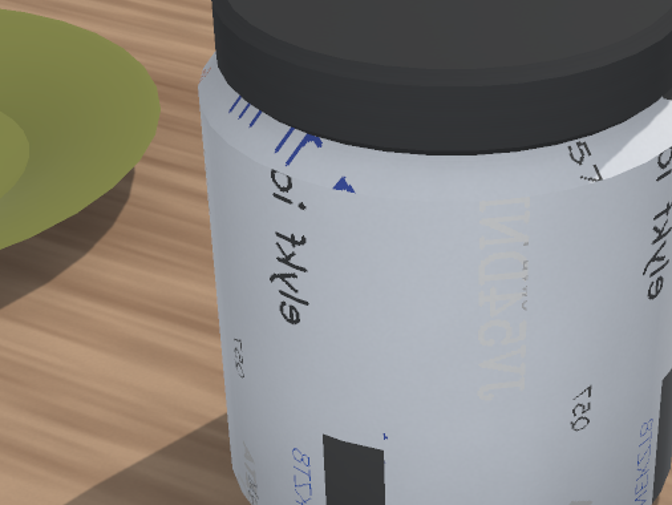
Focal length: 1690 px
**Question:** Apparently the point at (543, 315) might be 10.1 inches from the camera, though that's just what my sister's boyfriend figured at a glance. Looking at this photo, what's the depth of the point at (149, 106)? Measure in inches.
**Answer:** 17.8 inches

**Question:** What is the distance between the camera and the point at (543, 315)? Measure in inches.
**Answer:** 10.9 inches

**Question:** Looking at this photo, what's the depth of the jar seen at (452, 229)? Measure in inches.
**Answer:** 10.5 inches

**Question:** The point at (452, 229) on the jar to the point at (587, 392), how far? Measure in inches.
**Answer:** 1.7 inches

